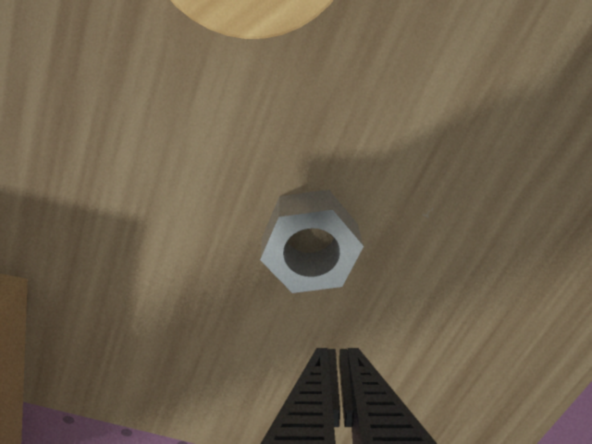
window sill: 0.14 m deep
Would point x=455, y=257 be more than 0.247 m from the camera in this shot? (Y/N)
N

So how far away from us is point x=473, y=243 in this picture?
0.204 m

